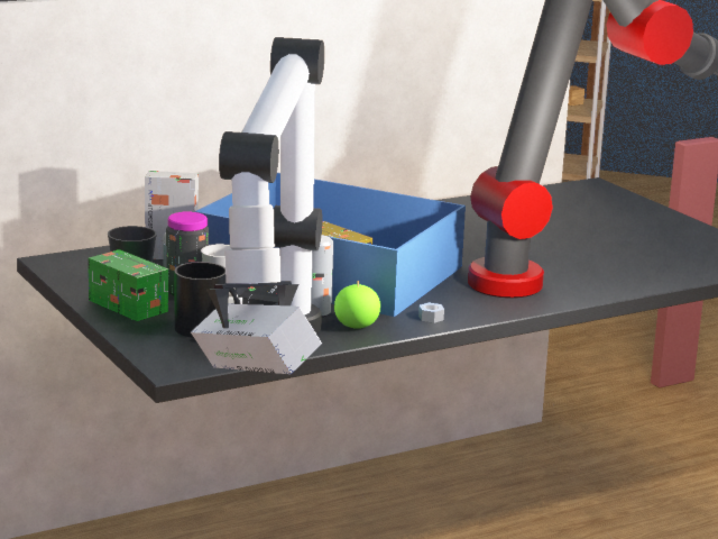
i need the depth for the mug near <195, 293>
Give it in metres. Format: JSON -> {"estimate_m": 2.69}
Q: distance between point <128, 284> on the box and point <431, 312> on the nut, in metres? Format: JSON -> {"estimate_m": 0.51}
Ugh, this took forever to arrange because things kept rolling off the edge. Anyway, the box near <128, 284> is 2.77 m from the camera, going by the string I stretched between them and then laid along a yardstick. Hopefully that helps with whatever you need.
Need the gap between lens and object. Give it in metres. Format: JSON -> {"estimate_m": 2.77}
